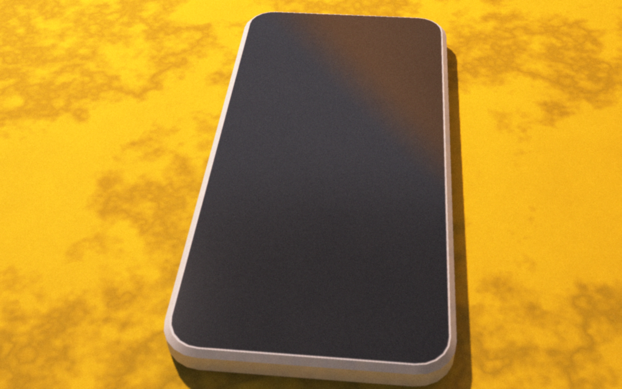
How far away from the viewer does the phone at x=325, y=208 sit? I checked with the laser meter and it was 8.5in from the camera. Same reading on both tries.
8.5in
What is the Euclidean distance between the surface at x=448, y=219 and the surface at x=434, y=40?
3.2in
